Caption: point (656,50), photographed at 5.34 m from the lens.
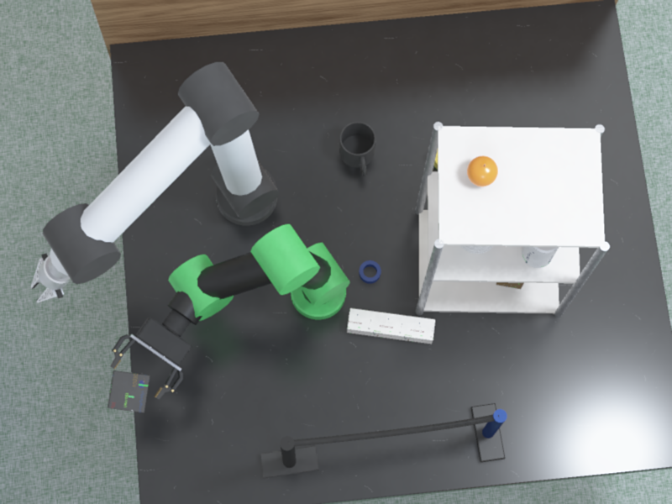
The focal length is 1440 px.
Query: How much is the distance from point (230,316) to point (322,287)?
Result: 0.38 m
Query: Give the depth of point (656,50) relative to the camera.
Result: 5.34 m
